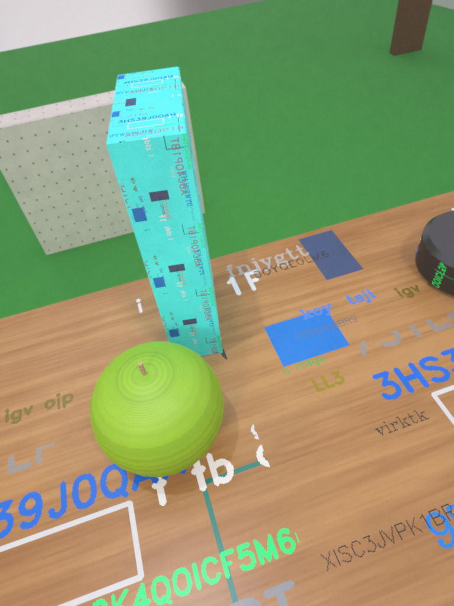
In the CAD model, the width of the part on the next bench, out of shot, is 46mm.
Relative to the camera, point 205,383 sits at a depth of 245mm.
